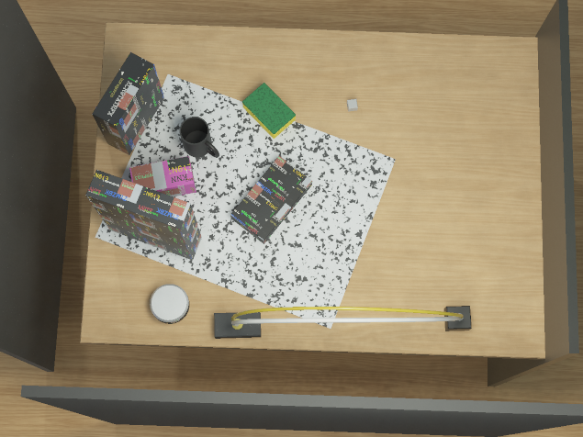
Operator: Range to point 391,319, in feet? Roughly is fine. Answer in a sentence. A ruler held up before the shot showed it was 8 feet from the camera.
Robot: It's 8 feet away.
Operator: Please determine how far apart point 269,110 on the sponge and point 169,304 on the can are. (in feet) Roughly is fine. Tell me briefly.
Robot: Straight line: 2 feet.
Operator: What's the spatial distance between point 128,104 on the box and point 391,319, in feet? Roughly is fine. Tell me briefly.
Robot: 3 feet
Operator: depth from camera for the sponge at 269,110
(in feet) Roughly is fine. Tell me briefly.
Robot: 9 feet from the camera.
